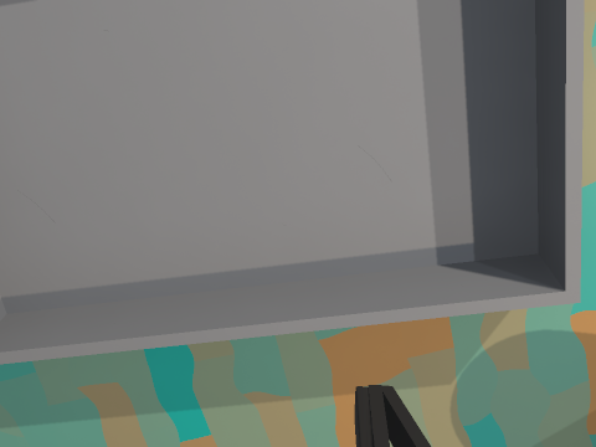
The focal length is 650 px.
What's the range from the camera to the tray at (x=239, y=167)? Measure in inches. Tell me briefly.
Maybe 11 in.
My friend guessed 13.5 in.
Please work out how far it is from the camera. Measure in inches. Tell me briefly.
Somewhere near 11 in.
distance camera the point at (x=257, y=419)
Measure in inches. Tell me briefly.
The point at (x=257, y=419) sits about 13.1 in away.
